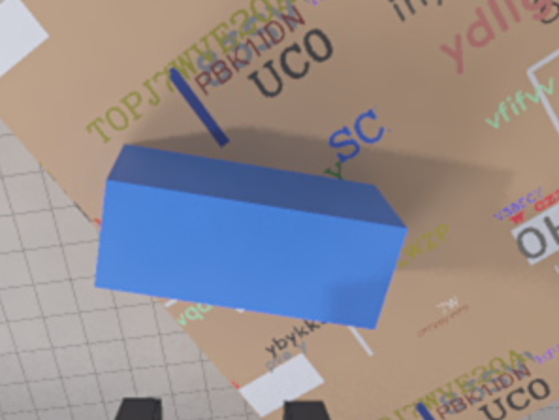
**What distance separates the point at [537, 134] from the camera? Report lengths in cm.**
About 19.2 centimeters.

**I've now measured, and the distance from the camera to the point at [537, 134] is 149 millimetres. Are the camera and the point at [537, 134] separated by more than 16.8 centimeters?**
No.

